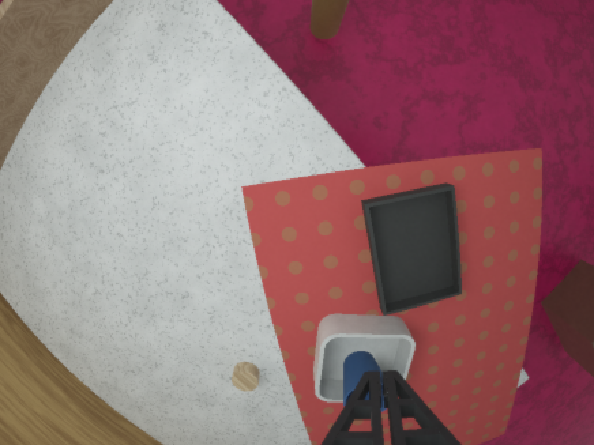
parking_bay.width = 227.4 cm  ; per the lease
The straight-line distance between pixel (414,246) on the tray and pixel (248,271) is 23.1 cm.
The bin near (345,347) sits 47.1 cm from the camera.
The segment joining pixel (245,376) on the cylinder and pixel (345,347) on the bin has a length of 16 cm.
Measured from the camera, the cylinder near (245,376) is 46.2 cm away.
